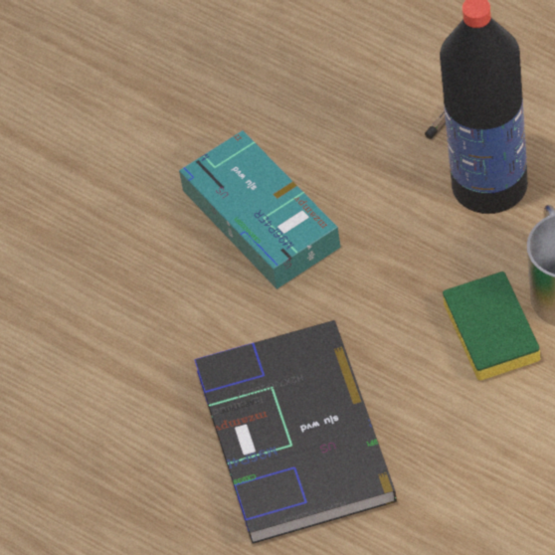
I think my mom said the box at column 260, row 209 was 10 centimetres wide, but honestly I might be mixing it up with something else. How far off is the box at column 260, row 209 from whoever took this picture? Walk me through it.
Real span ≈ 9.9 cm
Edge pixels: (229, 238), (291, 179)
Span in pixels = √((291 - 229)² + (238 - 179)²) = 86 px
Focal length ≈ 3290 px
Distance from the camera = focal length × real span / span in pixels = 3290 × 9.9 / 86 = 378.7 cm
